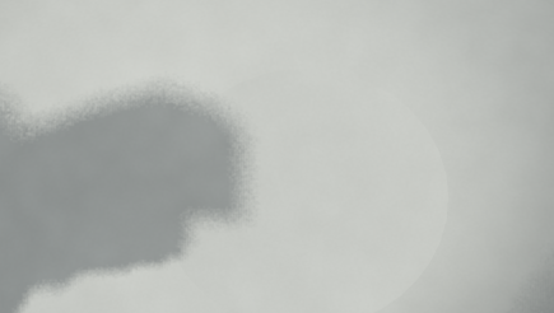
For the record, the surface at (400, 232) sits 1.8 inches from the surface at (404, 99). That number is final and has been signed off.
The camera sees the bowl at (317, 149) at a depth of 8.1 inches.
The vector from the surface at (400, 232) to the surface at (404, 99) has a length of 1.8 inches.
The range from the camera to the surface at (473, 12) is 6.8 inches.
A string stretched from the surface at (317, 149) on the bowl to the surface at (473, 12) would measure 2.5 inches.
